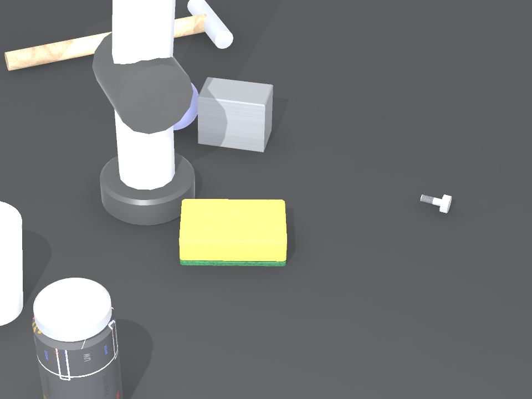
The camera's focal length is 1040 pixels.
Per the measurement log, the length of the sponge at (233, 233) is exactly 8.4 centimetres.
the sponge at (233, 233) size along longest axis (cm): 8.4
